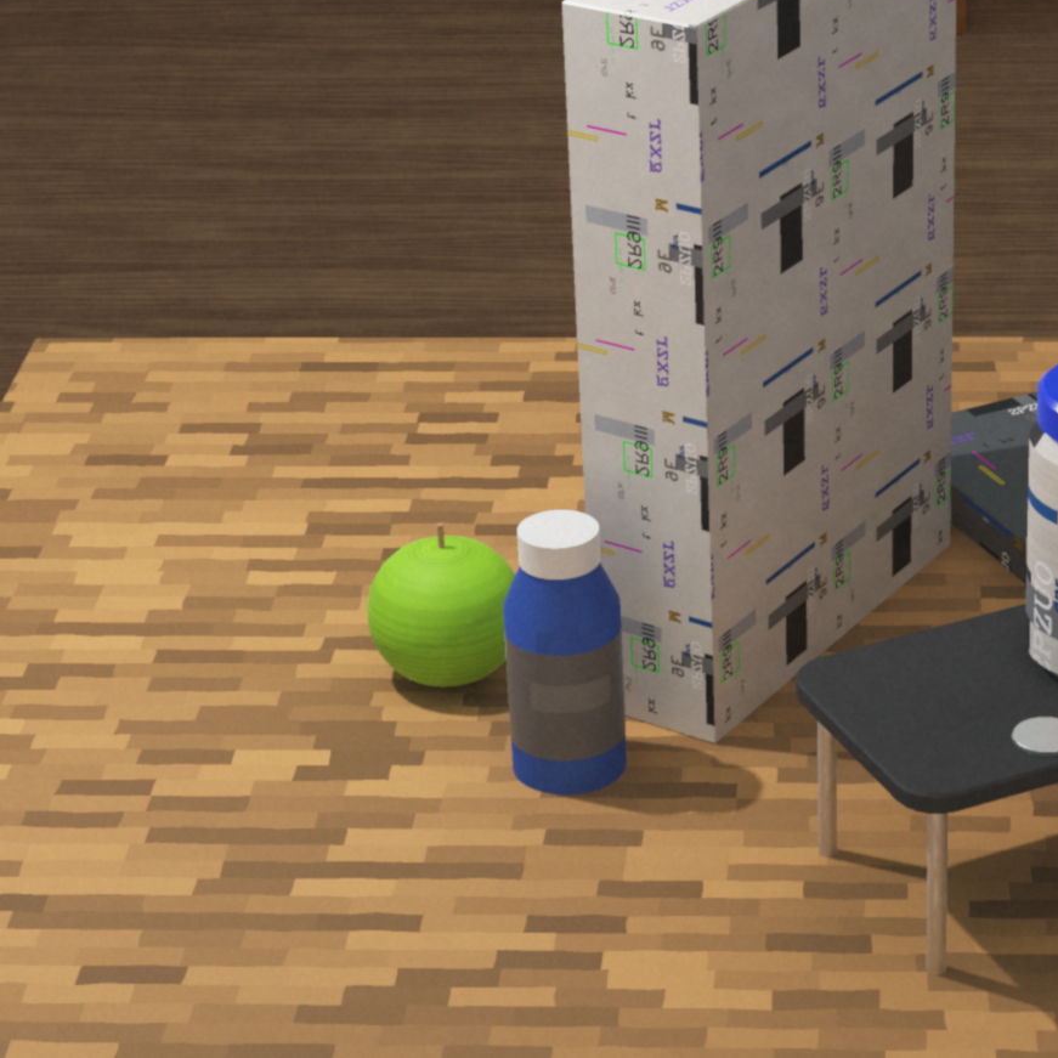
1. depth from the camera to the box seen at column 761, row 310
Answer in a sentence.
Measured from the camera, the box seen at column 761, row 310 is 1.25 m away.
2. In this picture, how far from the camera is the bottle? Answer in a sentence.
The distance from the camera to the bottle is 1.24 m.
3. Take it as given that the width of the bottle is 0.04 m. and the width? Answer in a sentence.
The true width of the bottle is 0.04 m.
